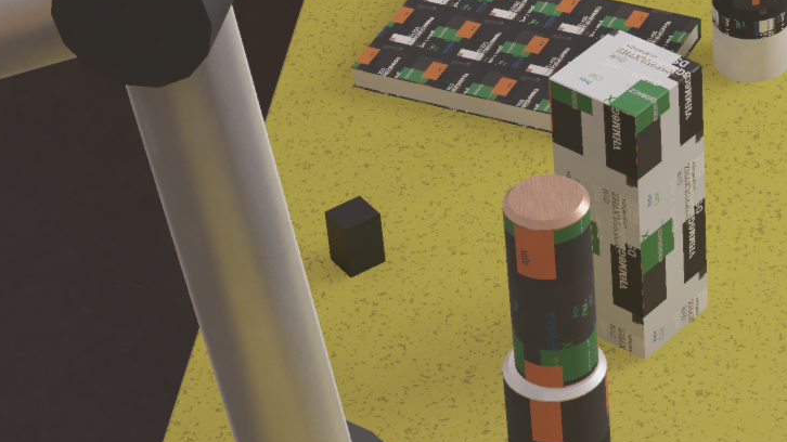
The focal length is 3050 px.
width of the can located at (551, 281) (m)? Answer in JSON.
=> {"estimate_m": 0.05}
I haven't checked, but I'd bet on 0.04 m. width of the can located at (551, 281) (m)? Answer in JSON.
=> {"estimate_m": 0.05}
